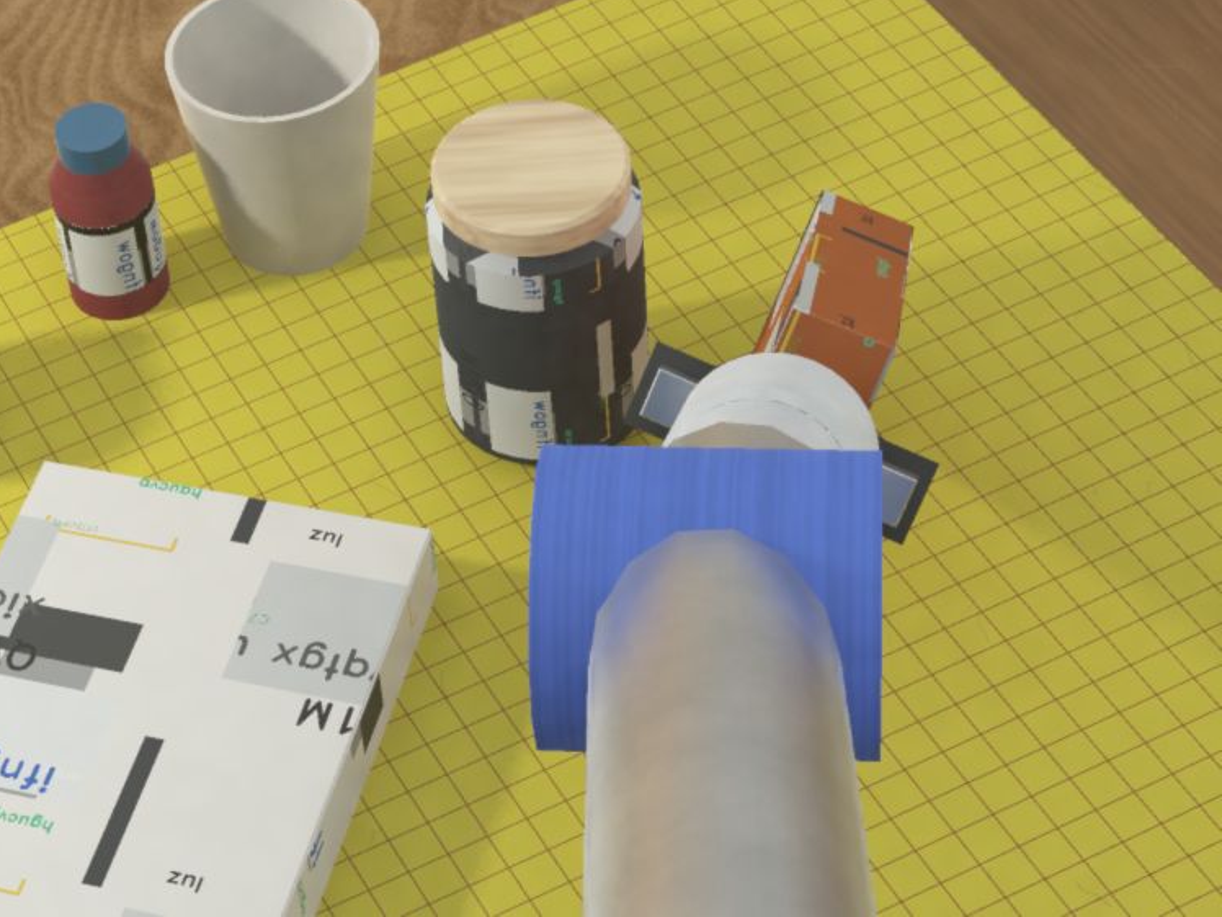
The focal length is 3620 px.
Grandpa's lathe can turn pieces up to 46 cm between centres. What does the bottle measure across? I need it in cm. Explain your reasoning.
Depth ≈ 149.6 cm
Edges: (56, 221), (155, 201)
Size in pixels = √((155 - 56)² + (221 - 201)²) = 101 px
Actual size = depth × size in pixels / focal length = 149.6 × 101 / 3620 = 4.2 cm
